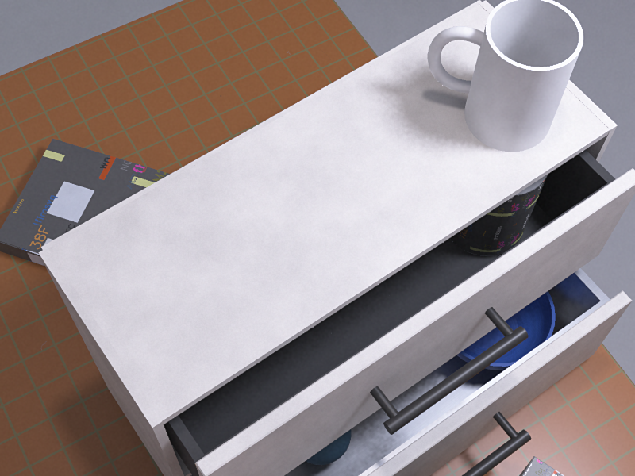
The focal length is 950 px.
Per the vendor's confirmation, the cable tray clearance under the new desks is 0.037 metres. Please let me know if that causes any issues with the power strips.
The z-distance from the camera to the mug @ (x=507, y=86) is 0.667 metres.
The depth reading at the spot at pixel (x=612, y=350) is 1.771 metres.
